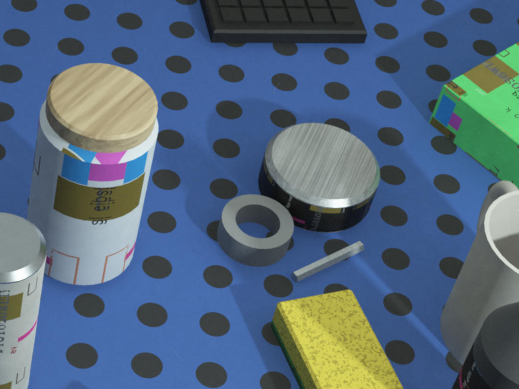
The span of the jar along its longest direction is 15 cm.
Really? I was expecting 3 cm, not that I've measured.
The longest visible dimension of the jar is 15 cm.
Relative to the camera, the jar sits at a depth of 93 cm.
